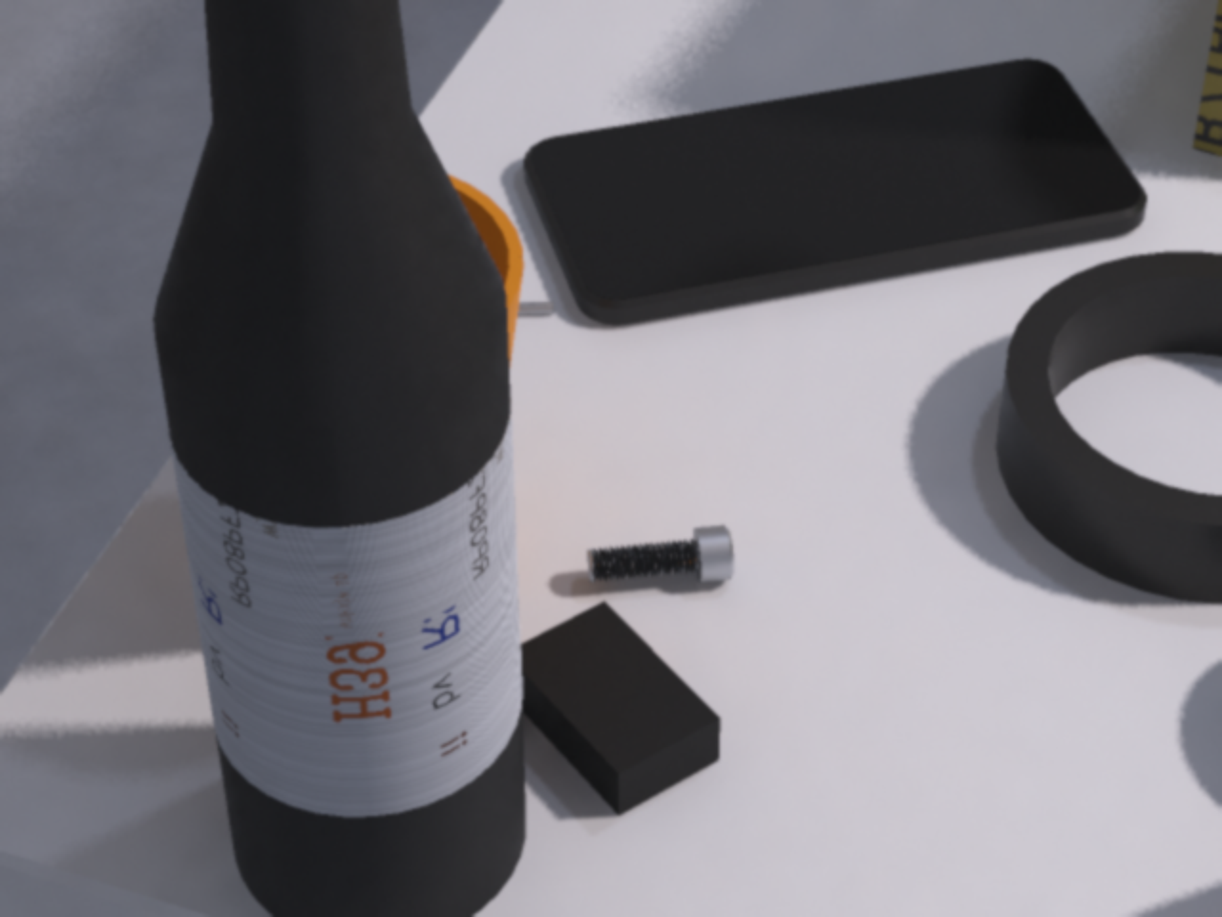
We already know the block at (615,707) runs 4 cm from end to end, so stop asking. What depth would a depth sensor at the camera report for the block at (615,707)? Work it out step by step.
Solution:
Physical span = 4.0 cm (your figure)
Edges: (544, 631), (681, 780)
Span in the image = √((681 − 544)² + (780 − 631)²) = 202 px
Focal length ≈ 2710 px
Depth = focal length × physical span / span in the image = 2710 × 4.0 / 202 = 53.7 cm
